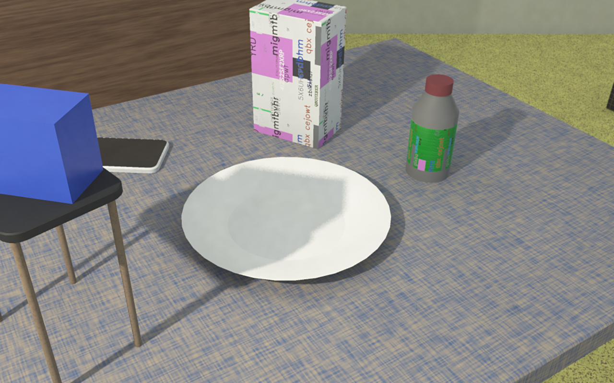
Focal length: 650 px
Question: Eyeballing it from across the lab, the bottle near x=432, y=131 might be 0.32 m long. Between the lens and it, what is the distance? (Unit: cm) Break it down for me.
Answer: Actual size ≈ 12.5 cm
Endpoints: (425, 182), (441, 74)
Size in the image = √((441 − 425)² + (182 − 74)²) = 109 px
Distance = focal length × actual size / size in the image = 650 × 12.5 / 109 = 74.5 cm
